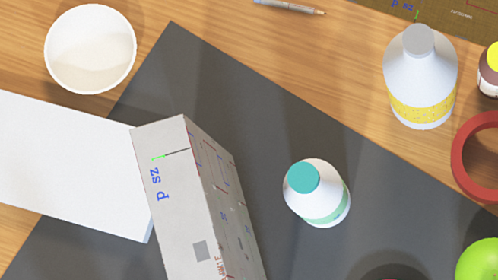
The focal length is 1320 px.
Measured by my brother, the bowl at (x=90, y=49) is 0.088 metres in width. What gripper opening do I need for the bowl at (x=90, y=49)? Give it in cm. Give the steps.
Physical size = 8.8 cm (given)
No estimate is needed, so the answer is 8.8 cm.
